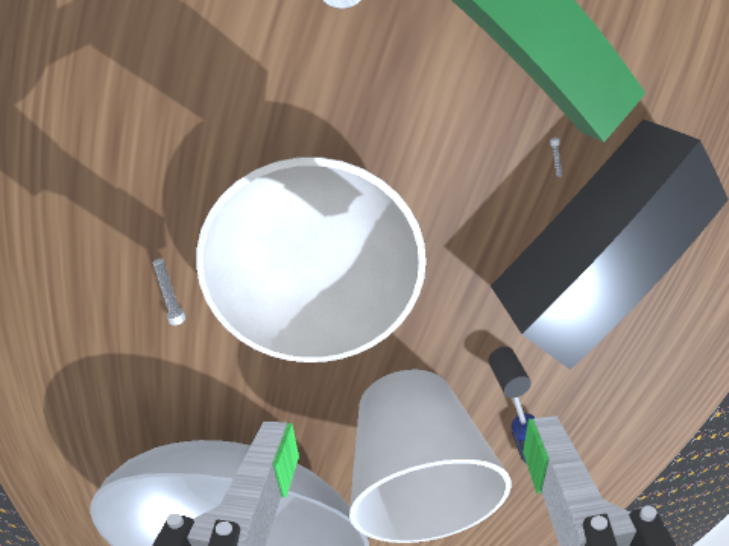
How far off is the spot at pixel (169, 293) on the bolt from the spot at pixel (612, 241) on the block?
The distance is about 20.7 cm.
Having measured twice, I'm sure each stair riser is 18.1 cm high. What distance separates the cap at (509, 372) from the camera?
The depth is 22.5 cm.
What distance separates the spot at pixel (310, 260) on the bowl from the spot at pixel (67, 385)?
About 18.9 cm apart.
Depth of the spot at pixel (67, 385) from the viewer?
Somewhere near 23 cm.
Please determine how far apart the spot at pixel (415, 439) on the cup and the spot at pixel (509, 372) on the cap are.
That's roughly 7.1 cm.
